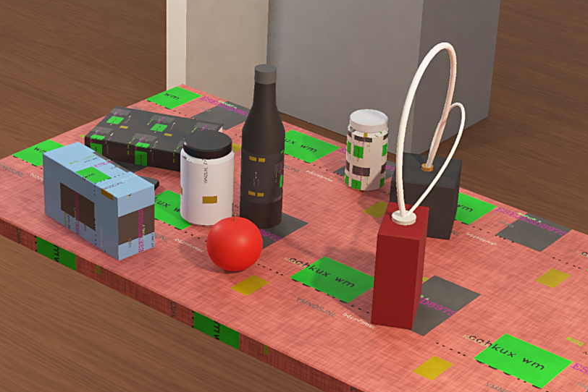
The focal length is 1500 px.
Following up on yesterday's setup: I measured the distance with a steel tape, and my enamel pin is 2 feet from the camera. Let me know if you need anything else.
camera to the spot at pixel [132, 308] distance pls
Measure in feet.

Approximately 10.1 feet.

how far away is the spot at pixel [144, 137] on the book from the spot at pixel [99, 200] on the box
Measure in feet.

Approximately 1 foot.

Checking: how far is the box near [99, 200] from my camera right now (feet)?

Approximately 6.6 feet.

